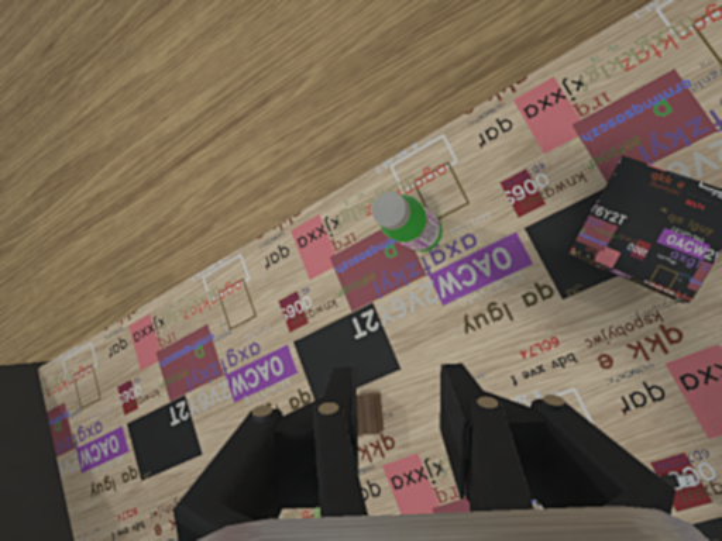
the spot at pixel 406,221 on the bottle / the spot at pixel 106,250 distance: 167.1 centimeters.
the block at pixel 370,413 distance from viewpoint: 46.9 centimeters.
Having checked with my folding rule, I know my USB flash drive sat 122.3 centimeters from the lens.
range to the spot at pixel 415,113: 129.9 centimeters.
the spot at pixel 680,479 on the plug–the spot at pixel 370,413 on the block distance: 27.3 centimeters.
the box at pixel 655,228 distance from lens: 38 centimeters.
